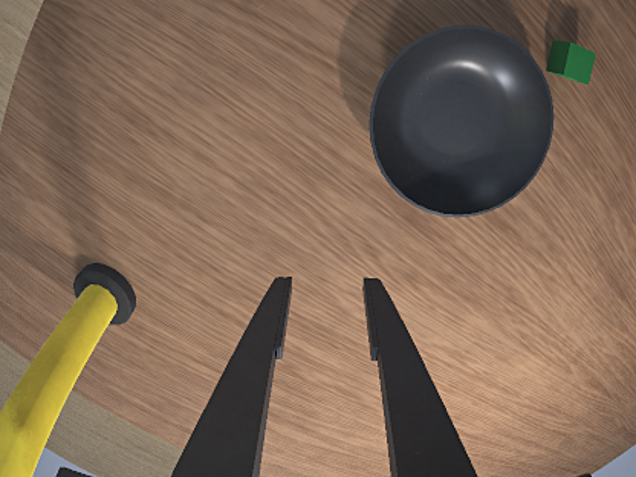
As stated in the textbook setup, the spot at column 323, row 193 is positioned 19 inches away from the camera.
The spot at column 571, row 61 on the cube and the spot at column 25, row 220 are 33.5 inches apart.
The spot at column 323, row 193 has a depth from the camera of 19 inches.
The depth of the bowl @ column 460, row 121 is 16.6 inches.
